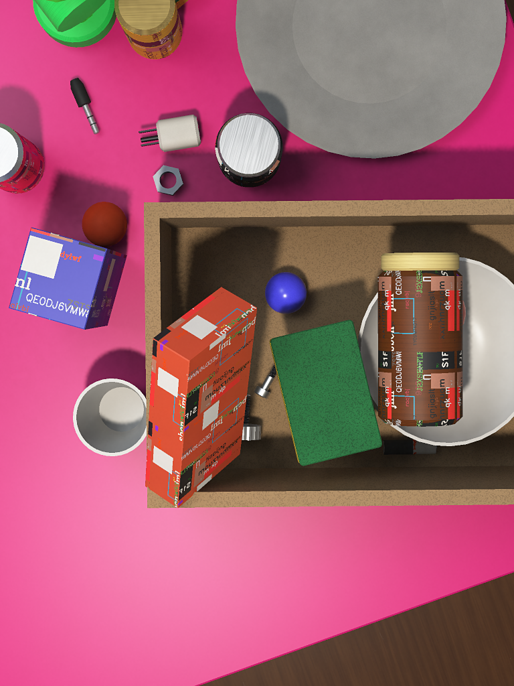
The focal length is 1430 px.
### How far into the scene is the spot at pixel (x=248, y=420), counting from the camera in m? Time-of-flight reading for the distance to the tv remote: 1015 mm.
It's about 1.39 metres away.

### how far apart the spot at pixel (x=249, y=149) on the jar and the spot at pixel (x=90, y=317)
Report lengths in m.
Around 0.21 metres, point to point.

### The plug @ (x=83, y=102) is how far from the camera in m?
Maybe 1.37 metres.

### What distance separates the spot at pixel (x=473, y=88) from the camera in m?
Looks like 1.36 metres.

